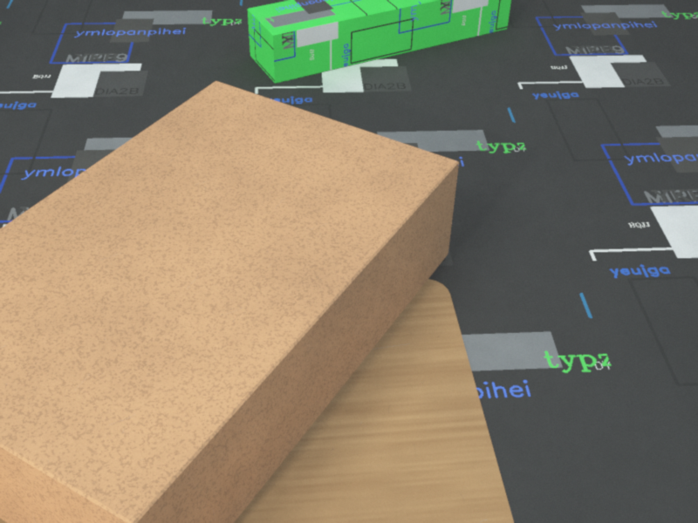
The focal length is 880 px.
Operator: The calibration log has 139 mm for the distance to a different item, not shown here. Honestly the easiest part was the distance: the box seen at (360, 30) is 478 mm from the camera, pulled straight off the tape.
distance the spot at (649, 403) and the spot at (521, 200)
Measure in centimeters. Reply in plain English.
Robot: In the real scene, the spot at (649, 403) and the spot at (521, 200) are separated by 12.1 centimetres, point to point.
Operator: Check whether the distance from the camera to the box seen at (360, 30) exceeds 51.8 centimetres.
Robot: no
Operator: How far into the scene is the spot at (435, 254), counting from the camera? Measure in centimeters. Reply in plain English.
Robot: Along the camera's viewing axis, the spot at (435, 254) is 35.1 centimetres out.
